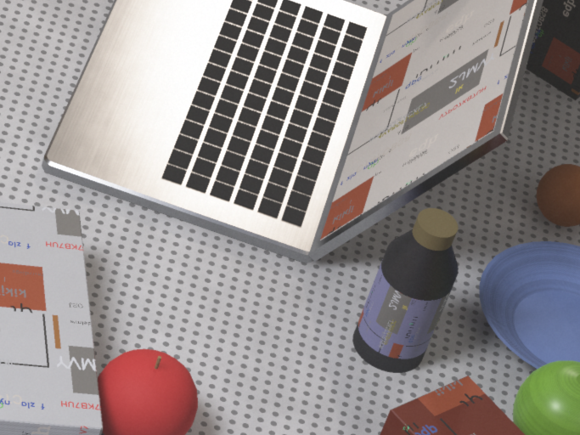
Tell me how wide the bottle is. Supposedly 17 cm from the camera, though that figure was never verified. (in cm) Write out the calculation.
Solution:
Distance from the camera ≈ 216.9 cm
Opposite edges: (376, 276), (445, 303)
Apparent size = √((445 - 376)² + (303 - 276)²) = 74 px
Focal length ≈ 3030 px
Physical size = distance from the camera × apparent size / focal length = 216.9 × 74 / 3030 = 5.3 cm
